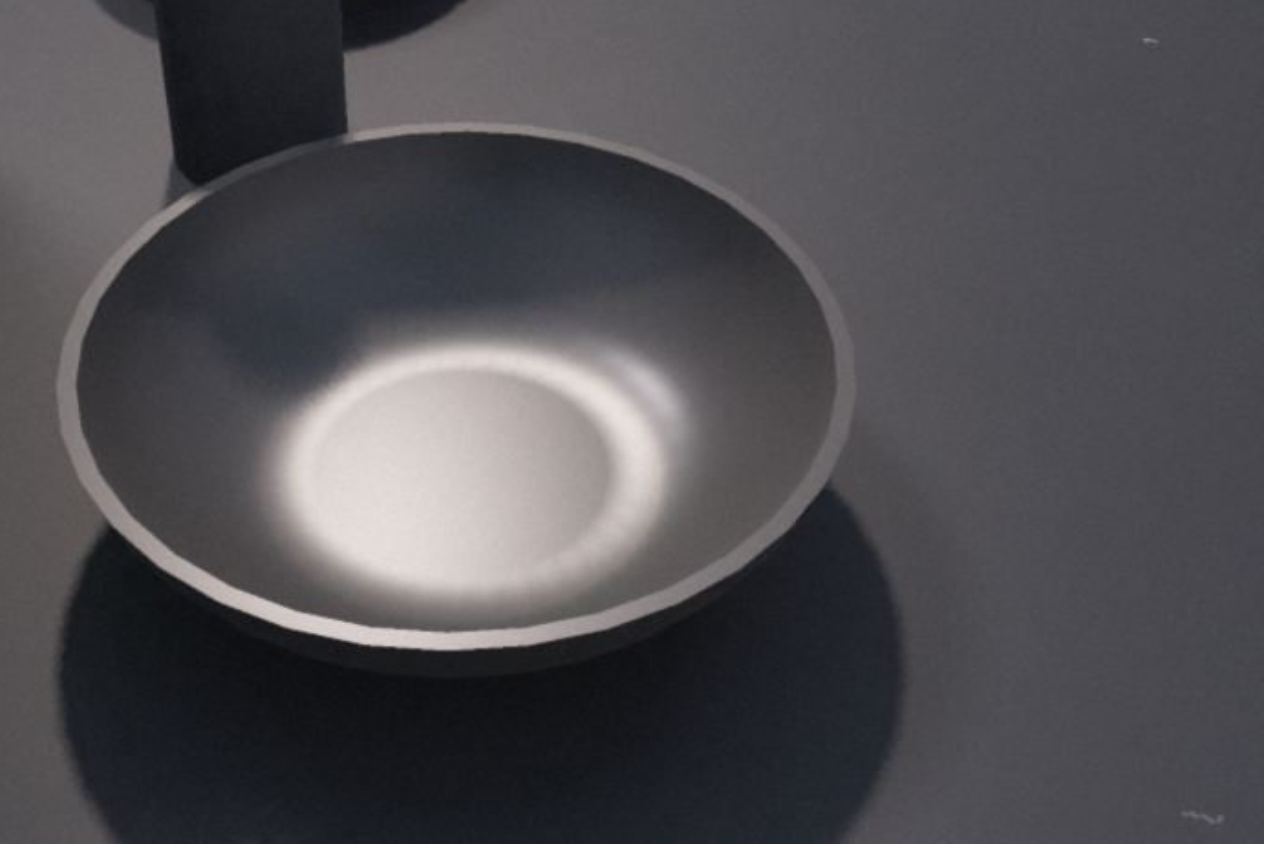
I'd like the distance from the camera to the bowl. 33.1 cm
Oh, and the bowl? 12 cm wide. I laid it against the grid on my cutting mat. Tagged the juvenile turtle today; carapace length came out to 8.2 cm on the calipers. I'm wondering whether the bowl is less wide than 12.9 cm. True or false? True
